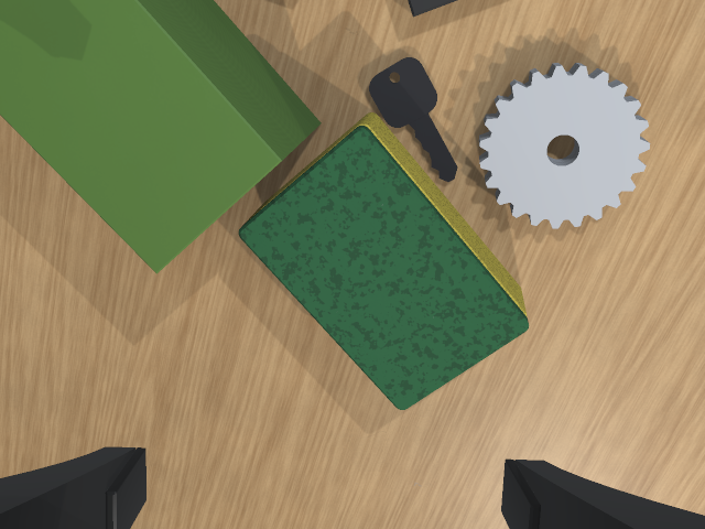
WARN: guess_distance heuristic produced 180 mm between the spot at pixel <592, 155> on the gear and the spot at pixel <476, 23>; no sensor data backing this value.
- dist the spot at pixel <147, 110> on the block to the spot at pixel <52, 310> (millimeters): 141
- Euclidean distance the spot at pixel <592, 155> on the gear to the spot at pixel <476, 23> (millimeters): 59
